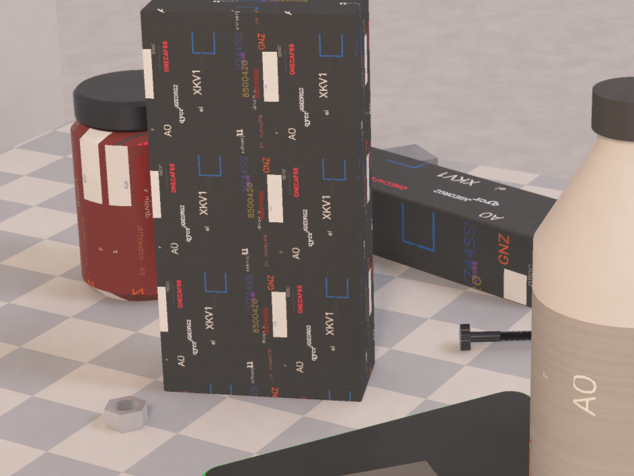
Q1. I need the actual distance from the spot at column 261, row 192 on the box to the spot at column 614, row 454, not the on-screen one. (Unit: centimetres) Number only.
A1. 20.9

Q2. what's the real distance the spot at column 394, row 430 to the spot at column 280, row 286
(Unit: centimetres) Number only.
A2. 7.9

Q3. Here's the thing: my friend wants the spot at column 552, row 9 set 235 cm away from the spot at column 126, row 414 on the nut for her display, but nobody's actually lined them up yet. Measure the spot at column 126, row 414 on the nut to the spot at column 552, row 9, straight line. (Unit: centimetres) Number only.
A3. 335.8

